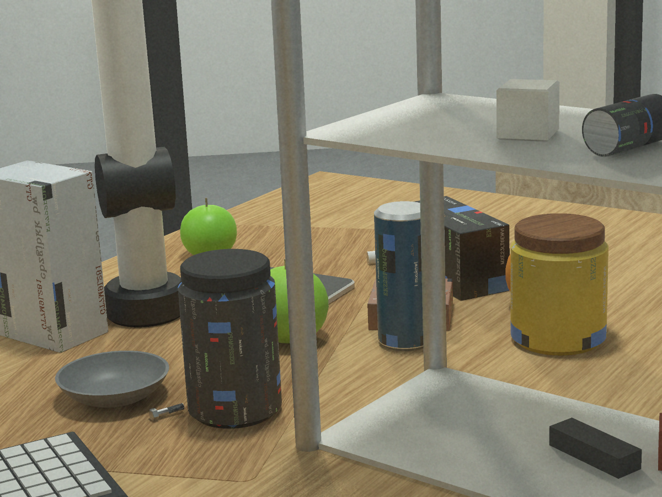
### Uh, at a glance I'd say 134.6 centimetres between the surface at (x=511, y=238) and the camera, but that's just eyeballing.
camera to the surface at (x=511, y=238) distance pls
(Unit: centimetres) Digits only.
158.2

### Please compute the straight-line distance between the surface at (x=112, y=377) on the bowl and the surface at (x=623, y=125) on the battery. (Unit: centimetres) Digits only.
54.8

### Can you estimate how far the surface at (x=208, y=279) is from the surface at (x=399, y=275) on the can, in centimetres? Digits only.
22.8

